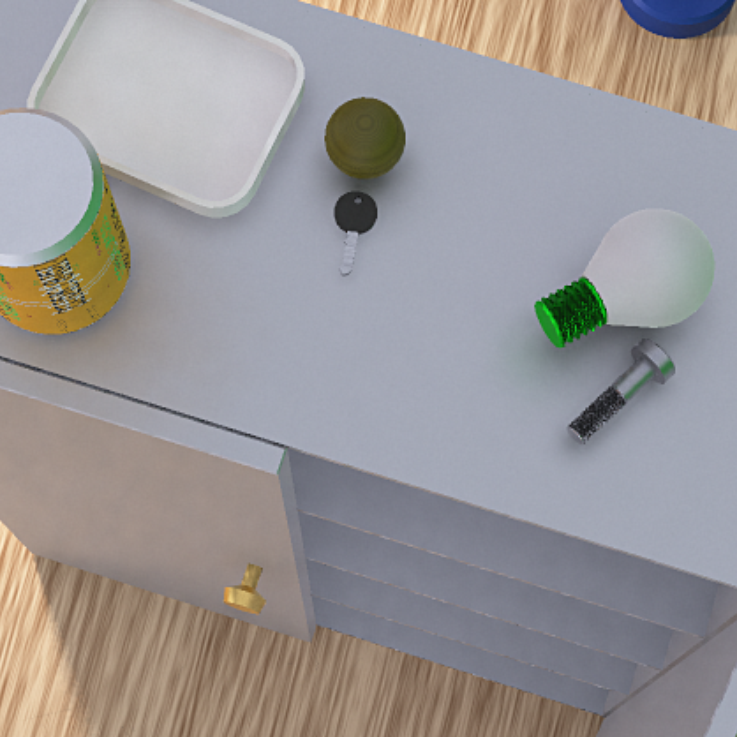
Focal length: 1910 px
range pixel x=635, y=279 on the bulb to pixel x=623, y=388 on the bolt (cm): 5
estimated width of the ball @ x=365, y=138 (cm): 4
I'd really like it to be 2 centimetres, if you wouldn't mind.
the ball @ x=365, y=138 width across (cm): 4
